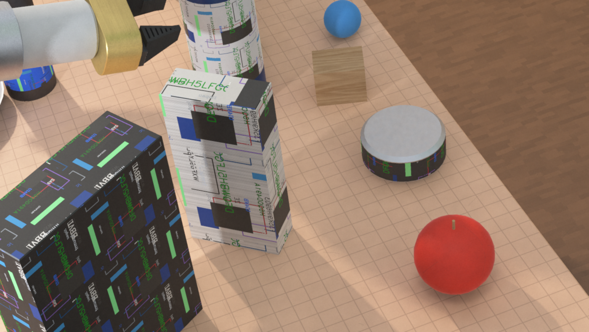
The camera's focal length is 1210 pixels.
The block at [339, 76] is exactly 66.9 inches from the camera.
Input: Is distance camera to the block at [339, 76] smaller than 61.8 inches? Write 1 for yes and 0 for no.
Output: 0
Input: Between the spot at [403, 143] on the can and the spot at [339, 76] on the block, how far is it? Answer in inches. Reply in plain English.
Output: Straight line: 6.5 inches.
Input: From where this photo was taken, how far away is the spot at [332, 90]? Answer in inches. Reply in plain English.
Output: That's 67.6 inches.
